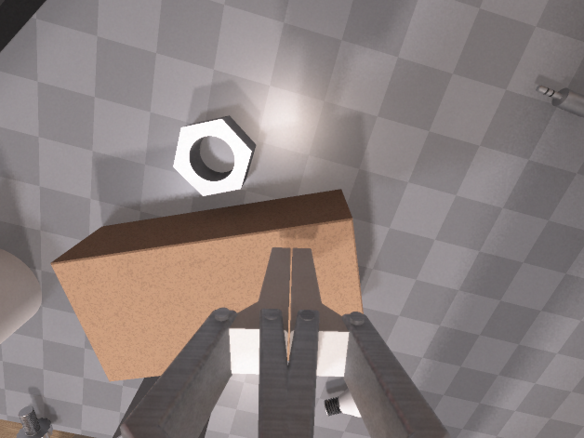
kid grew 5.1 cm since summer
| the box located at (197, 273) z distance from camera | 17 cm. |
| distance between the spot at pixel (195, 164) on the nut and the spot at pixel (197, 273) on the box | 6 cm. |
